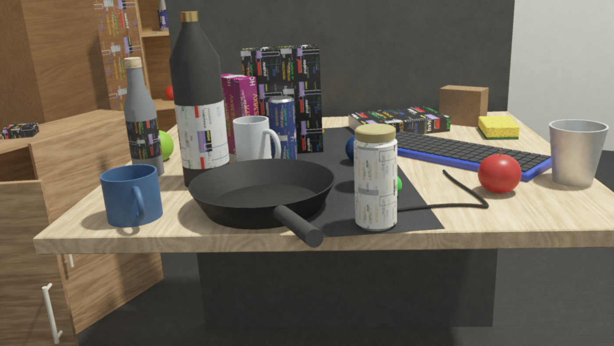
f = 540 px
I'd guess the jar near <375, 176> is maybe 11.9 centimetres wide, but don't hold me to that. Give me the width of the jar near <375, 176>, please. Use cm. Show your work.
Depth ≈ 76.8 cm
Edges: (354, 177), (396, 177)
Span in the image = 396 − 354 = 42 px
True span = depth × span in the image ÷ focal length = 76.8 × 42 ÷ 540 = 6.0 cm
